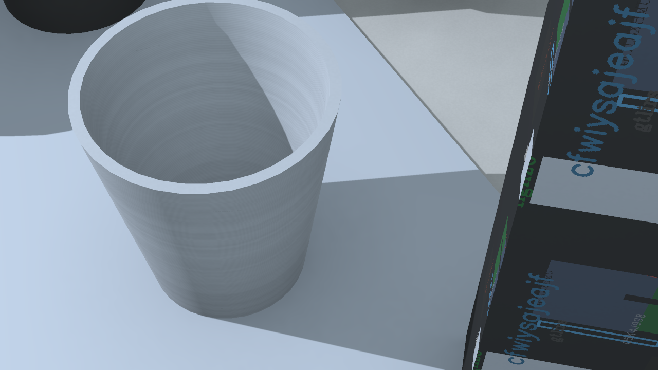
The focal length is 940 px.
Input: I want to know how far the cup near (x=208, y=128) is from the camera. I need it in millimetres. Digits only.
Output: 289
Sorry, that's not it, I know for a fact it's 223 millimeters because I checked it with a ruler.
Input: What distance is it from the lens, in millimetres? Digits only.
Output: 223
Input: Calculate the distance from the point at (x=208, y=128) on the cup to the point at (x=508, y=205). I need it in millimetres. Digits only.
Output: 94
